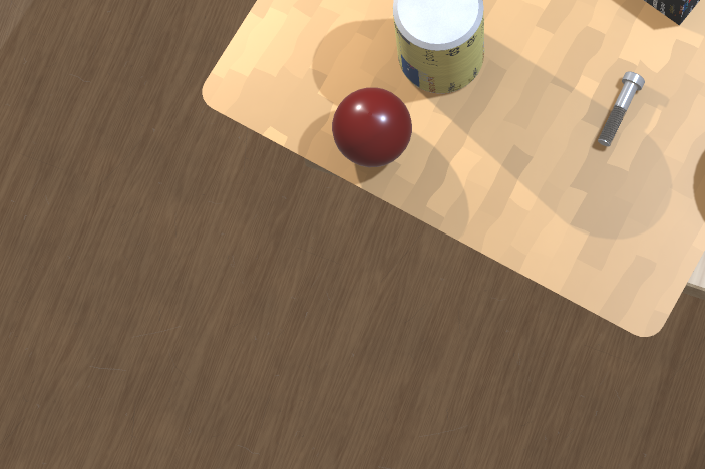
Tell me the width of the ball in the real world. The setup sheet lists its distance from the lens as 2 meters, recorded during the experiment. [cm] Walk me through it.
Depth = 200.0 cm (your figure)
Endpoints: (332, 127), (411, 127)
Size in the image = 411 − 332 = 79 px
Focal length ≈ 2310 px
Real size = depth × size in the image / focal length = 200.0 × 79 / 2310 = 6.8 cm
